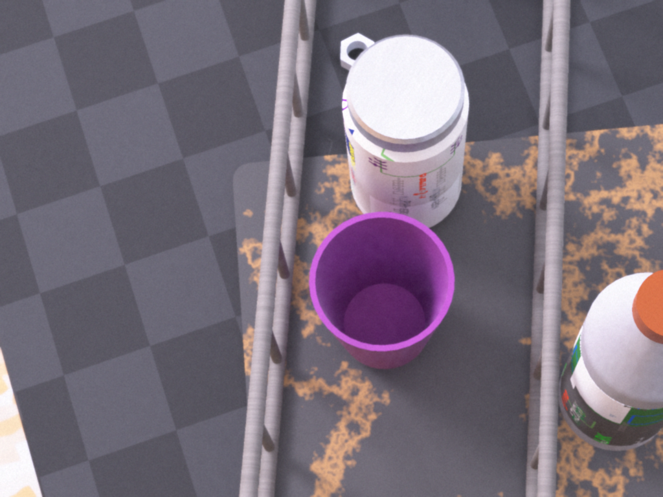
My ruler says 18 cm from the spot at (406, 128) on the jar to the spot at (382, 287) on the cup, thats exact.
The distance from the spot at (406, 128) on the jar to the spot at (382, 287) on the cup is 18 cm.
